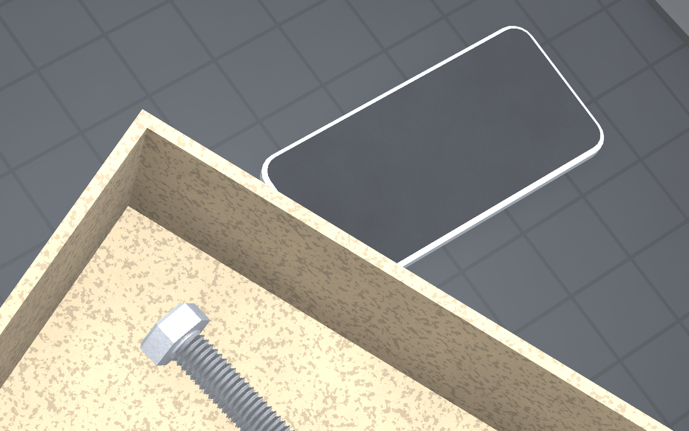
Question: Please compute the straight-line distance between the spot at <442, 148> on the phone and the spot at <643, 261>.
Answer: 3.8 inches

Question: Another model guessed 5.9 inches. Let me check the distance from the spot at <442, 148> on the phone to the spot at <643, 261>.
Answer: 3.8 inches

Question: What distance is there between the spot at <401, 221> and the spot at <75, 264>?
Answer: 5.5 inches

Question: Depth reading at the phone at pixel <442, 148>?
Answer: 34.1 inches

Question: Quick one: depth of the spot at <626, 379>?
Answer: 33.4 inches

